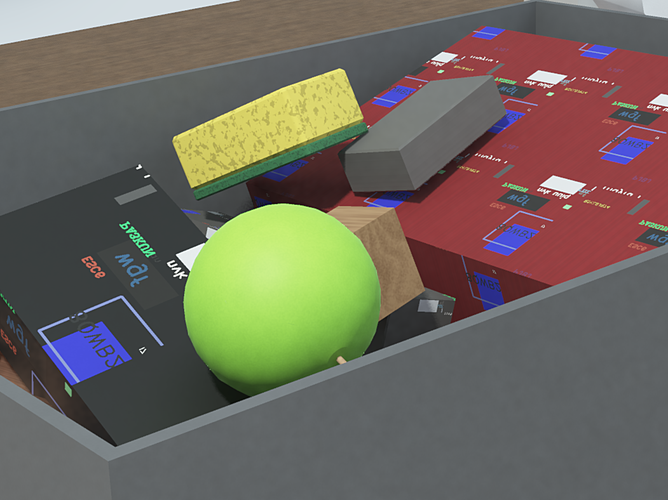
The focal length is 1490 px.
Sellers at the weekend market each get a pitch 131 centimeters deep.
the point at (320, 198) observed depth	83 centimeters
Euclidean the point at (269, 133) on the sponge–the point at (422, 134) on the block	8 centimeters
